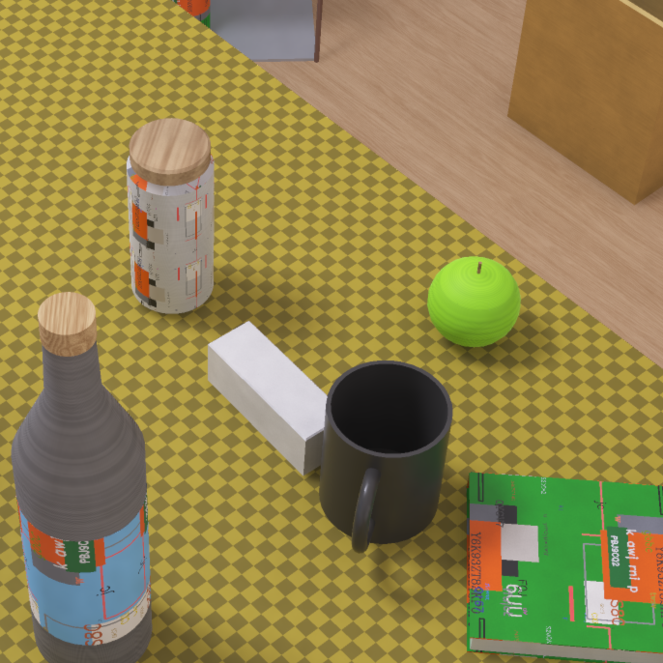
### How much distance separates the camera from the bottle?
1.026m from the camera.

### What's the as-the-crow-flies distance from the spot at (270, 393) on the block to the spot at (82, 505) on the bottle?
~0.27m

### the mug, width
I'd put it at 0.078m.

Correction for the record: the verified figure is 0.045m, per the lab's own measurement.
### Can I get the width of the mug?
No need to estimate: it's 0.045m.

